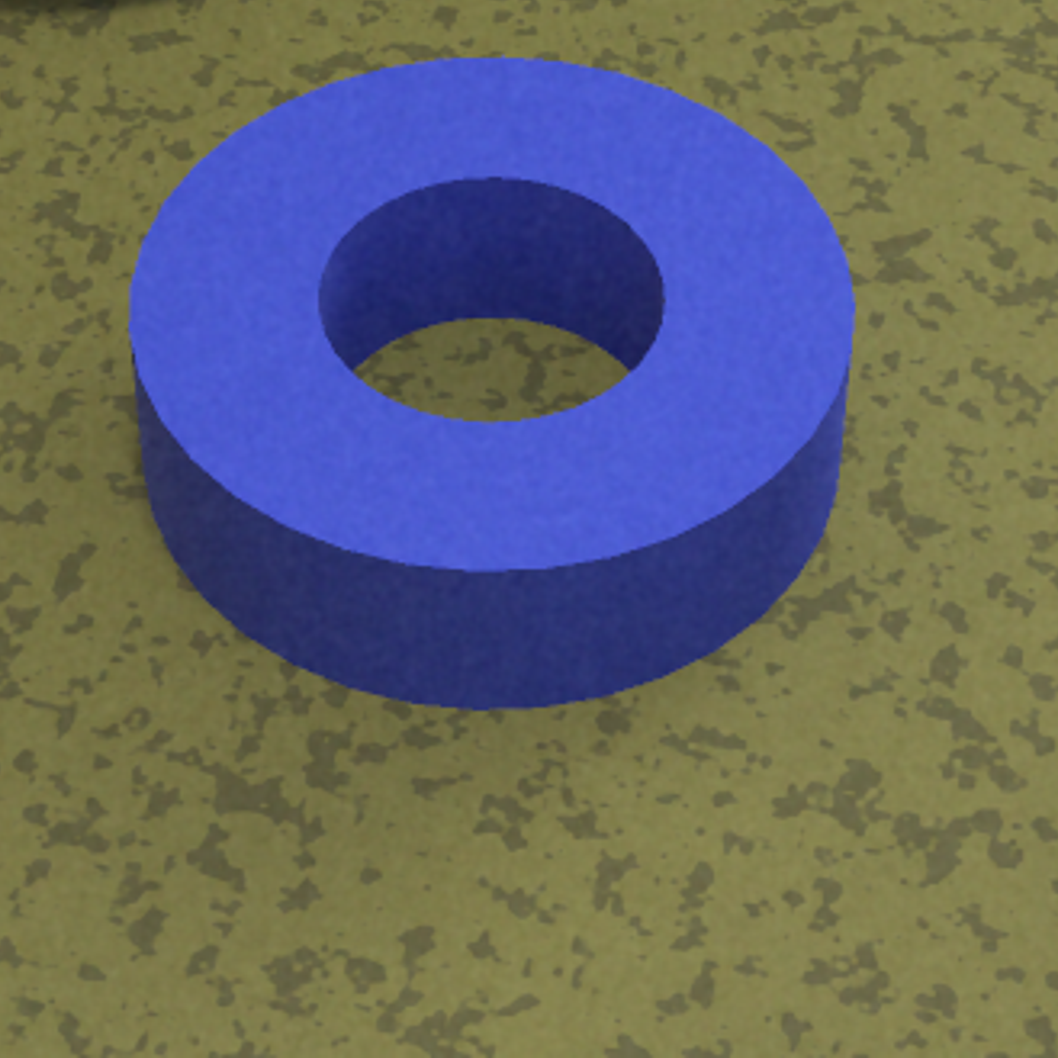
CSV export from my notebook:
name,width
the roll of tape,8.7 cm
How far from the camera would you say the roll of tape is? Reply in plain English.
The camera is 42.6 cm from the roll of tape.

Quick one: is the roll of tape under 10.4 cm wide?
yes

